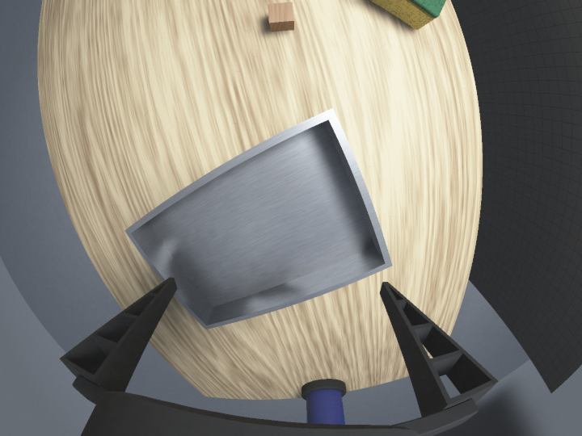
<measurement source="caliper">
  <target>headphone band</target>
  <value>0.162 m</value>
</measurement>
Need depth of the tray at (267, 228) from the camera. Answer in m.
0.222 m

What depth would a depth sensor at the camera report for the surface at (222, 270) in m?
0.245 m

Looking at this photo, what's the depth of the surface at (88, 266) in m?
1.097 m

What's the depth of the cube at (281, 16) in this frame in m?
0.13 m

